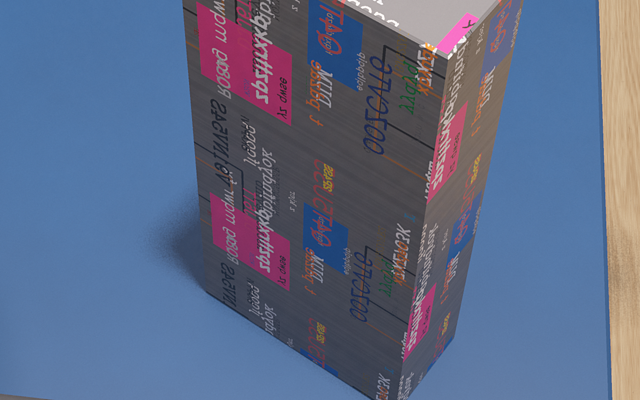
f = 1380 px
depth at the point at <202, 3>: 0.39 metres
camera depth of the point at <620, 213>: 1.42 metres
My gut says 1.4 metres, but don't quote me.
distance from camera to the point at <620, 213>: 1.42 metres
